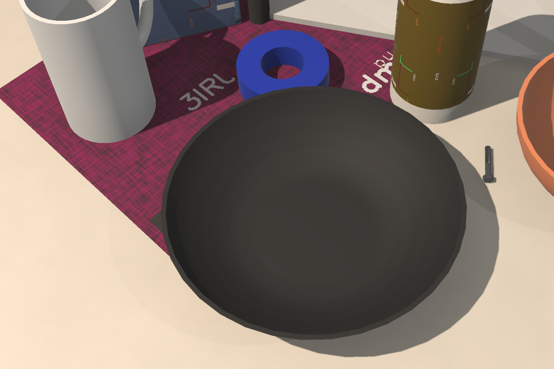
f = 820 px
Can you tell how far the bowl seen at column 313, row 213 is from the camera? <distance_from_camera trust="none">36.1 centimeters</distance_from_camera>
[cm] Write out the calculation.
Physical size ≈ 18.3 cm
Edges: (161, 216), (466, 209)
Size in pixels = sqrt((466 - 161)^2 + (216 - 209)^2) = 305 px
Depth = focal length * physical size / size in pixels = 820 * 18.3 / 305 = 49.2 cm
